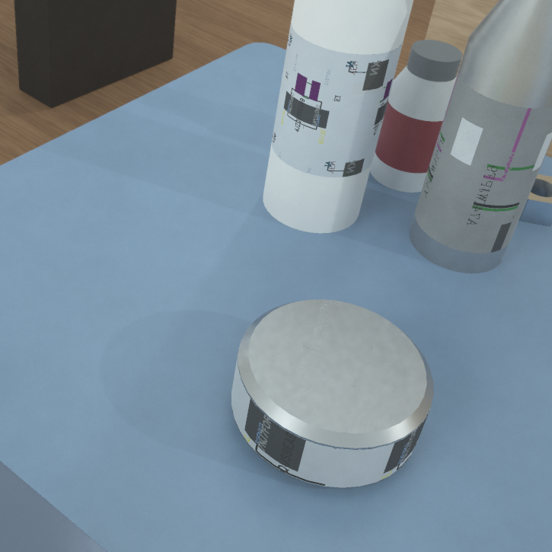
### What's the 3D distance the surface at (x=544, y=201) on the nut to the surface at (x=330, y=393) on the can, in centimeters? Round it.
24cm.

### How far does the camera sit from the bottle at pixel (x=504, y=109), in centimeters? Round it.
39cm.

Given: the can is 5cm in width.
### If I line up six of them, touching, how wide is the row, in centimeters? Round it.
30cm.

